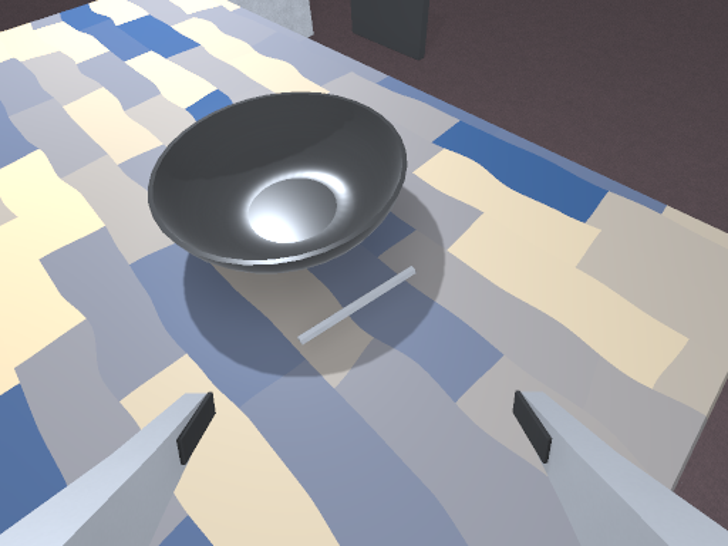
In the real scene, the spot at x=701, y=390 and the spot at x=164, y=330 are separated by 29.6 centimetres, point to point.
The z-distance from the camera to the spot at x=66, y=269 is 24.8 centimetres.
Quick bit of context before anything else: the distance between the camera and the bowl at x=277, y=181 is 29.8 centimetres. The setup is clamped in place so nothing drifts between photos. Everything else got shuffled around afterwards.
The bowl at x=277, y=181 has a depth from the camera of 29.8 centimetres.
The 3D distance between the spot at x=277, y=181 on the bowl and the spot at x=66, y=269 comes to 16.4 centimetres.
